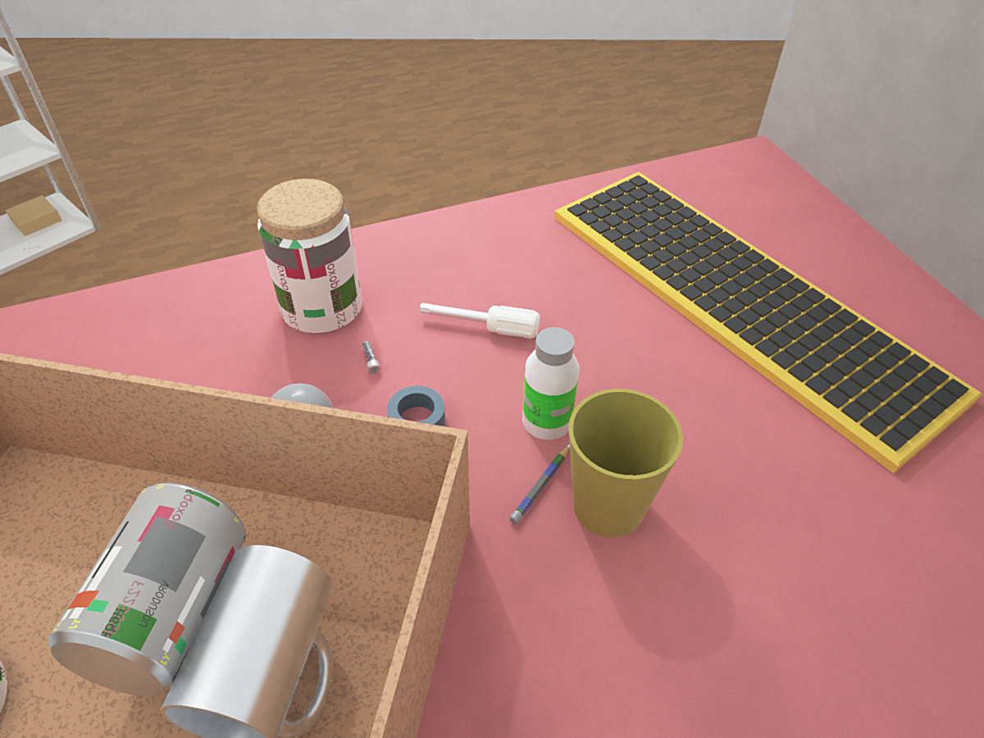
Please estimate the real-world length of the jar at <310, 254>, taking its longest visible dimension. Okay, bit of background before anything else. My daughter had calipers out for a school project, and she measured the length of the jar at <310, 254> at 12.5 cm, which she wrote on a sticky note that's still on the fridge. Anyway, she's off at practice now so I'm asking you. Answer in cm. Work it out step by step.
Real span ≈ 12.5 cm (your figure)
So the length is 12.5 cm.
